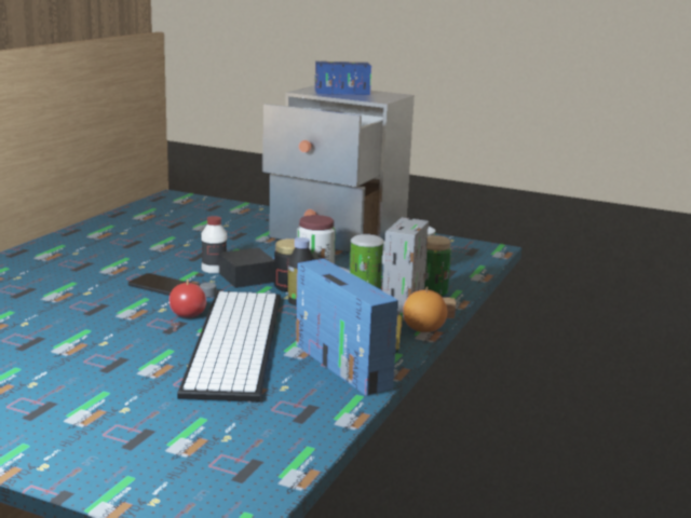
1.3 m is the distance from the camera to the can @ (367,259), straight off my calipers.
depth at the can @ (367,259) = 1.3 m.
